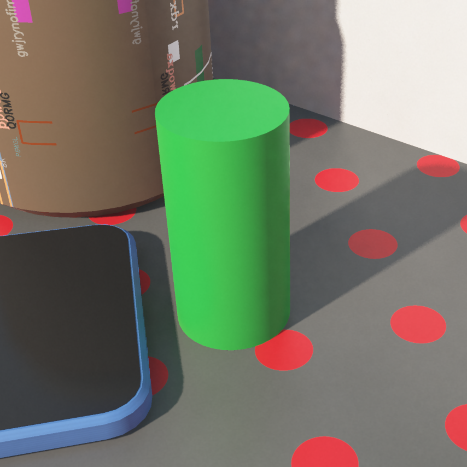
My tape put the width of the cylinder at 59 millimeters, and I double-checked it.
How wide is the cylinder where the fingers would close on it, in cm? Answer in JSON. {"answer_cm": 5.9}
